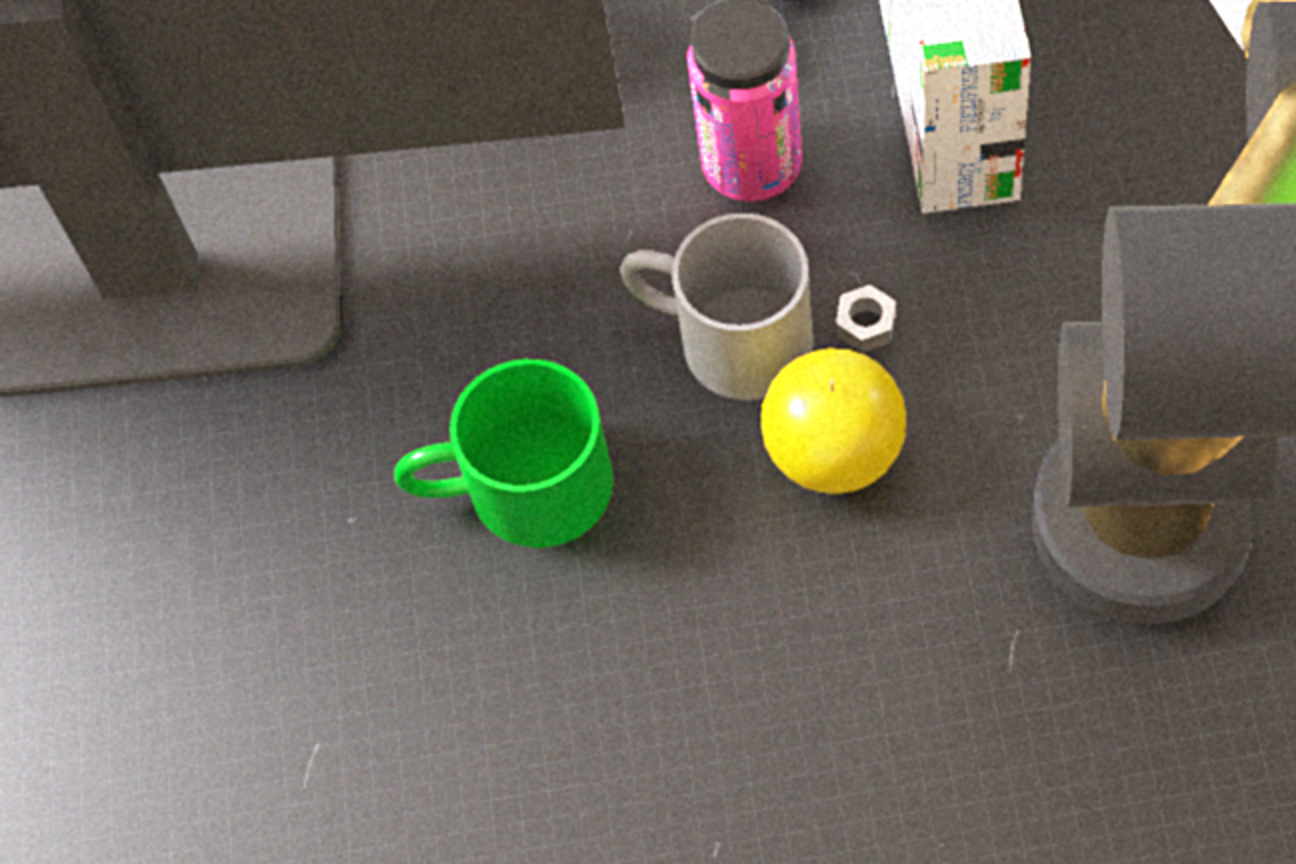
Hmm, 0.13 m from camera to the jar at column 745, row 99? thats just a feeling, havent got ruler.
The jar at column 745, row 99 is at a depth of 1.43 m.
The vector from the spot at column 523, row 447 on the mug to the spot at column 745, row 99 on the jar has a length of 0.24 m.
